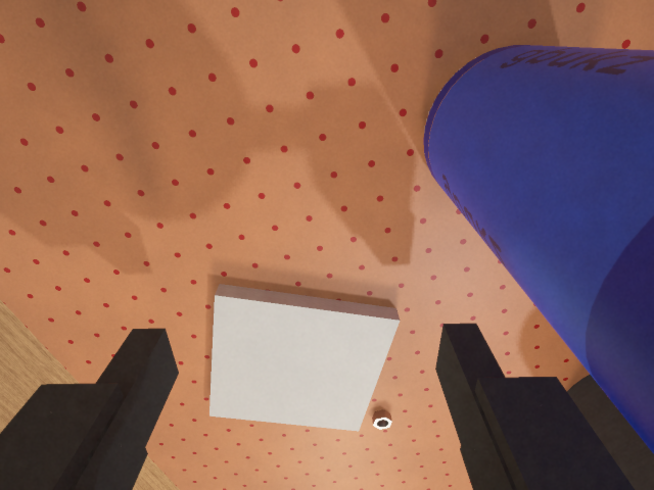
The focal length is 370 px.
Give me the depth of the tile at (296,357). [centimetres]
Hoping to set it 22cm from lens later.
17.4cm
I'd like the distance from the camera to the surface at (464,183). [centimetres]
9.1cm
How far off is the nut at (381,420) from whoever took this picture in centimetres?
21.1cm
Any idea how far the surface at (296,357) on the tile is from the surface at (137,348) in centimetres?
7.5cm
